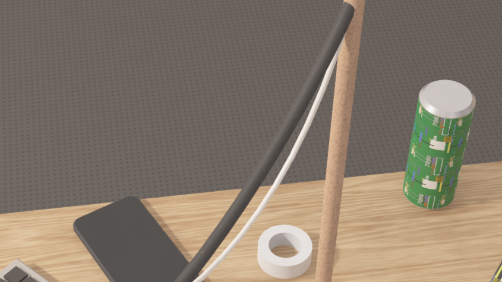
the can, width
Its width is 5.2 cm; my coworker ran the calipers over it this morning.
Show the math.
Real span ~ 5.2 cm (as stated)
No estimate is needed, so the answer is 5.2 cm.
